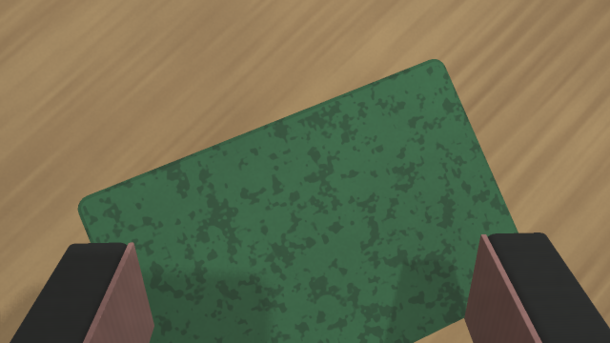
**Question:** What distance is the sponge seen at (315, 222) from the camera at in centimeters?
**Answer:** I'd estimate 11.9 cm.

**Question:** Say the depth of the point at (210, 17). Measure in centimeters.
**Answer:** About 15.3 cm from the camera.

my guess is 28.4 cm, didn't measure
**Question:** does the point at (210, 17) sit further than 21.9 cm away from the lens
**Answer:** no

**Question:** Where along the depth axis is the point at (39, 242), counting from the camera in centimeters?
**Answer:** 14.1 cm, roughly.

